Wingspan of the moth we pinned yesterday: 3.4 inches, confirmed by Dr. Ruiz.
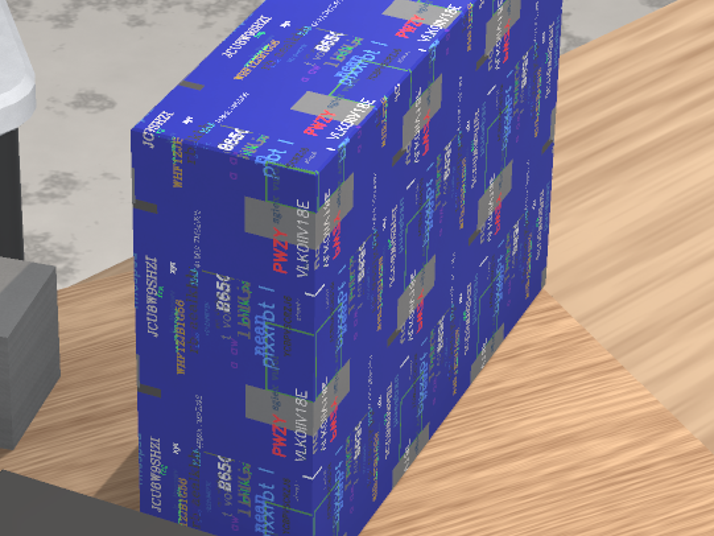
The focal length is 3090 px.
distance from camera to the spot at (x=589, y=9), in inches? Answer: 119.2 inches
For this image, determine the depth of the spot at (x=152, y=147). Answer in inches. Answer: 36.3 inches
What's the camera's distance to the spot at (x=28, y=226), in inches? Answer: 105.2 inches
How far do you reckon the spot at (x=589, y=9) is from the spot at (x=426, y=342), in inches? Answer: 79.7 inches
